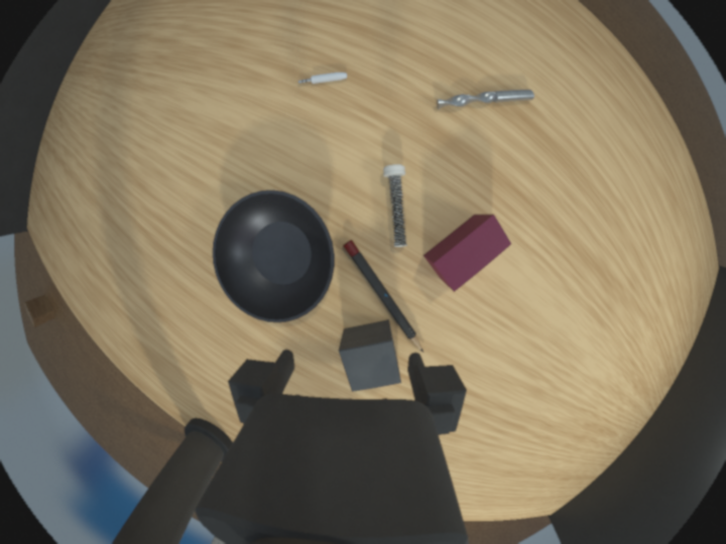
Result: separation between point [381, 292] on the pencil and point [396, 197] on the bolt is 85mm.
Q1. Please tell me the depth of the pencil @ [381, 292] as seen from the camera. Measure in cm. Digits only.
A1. 22.9

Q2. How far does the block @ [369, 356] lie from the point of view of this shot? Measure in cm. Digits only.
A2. 20.4

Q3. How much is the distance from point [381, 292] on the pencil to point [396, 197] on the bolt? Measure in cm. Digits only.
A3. 8.5

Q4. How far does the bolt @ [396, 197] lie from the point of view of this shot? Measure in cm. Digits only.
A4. 20.7

